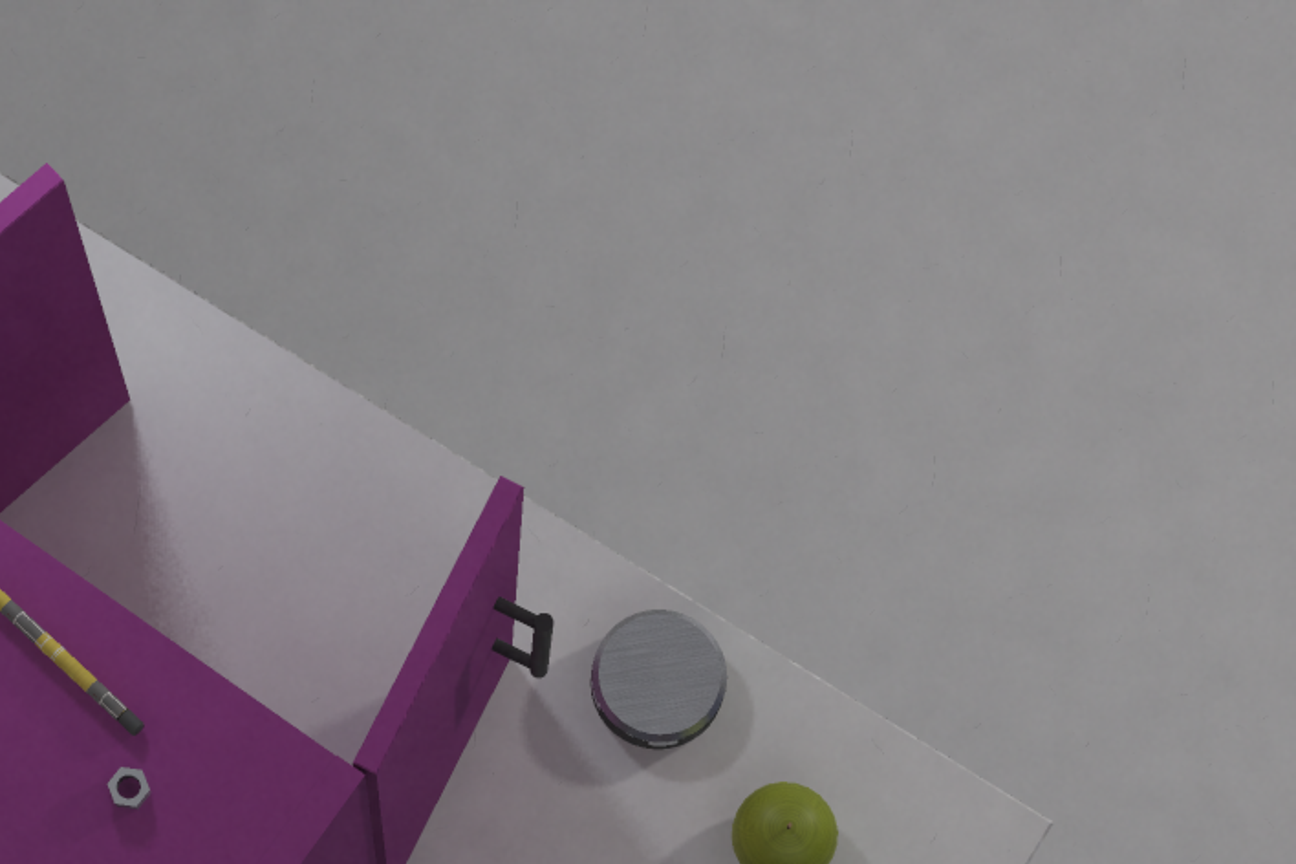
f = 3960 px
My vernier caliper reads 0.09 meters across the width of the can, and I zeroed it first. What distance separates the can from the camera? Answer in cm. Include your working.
Physical size: about 9.0 cm (from the question)
Endpoints: (592, 679), (725, 679)
Size in the image = 725 - 592 = 133 px
Depth = focal length * physical size / size in the image = 3960 * 9.0 / 133 = 268.0 cm
